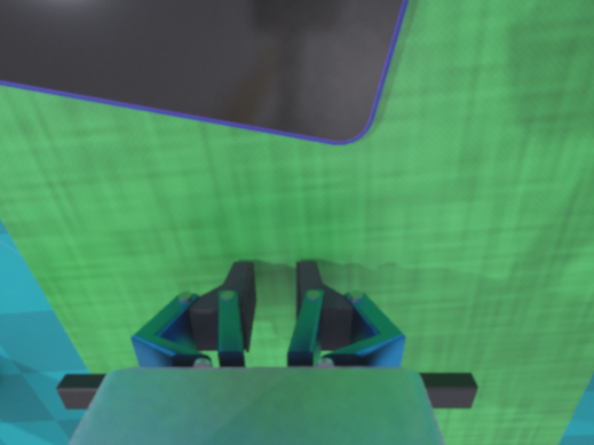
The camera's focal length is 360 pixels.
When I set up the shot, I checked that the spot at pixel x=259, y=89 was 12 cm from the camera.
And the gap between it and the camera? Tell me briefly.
Using the given value, 12 cm.
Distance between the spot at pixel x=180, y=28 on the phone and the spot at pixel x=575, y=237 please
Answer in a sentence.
I get 18 cm.
